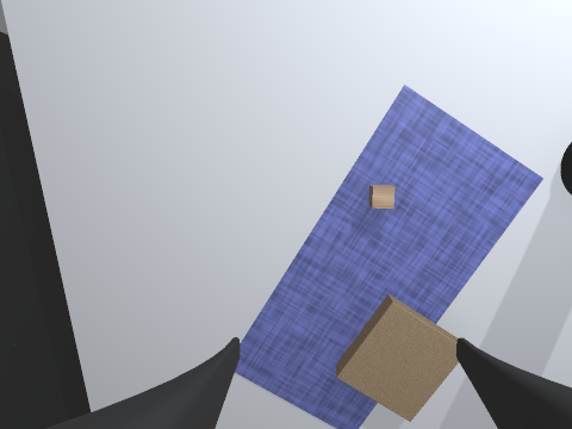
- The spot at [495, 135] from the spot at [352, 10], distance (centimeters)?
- 21.9 cm
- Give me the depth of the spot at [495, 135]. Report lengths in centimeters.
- 33.4 cm
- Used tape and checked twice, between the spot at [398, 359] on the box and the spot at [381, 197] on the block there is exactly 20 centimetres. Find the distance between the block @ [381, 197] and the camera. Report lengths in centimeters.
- 32.9 cm
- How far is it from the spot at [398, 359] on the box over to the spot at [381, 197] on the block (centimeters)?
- 20 cm
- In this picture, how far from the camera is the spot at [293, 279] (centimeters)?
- 38.2 cm
